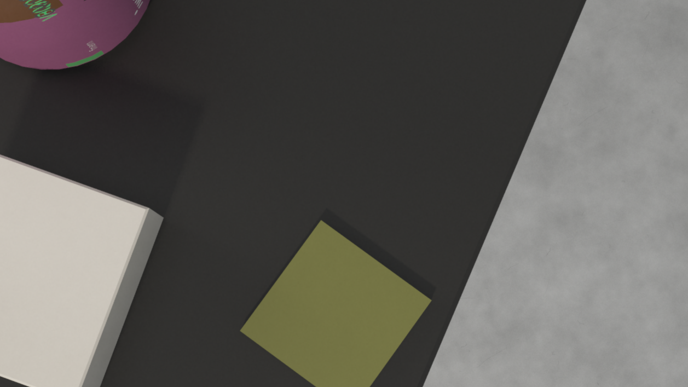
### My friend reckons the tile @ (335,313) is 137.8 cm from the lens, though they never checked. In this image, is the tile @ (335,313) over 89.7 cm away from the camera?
no

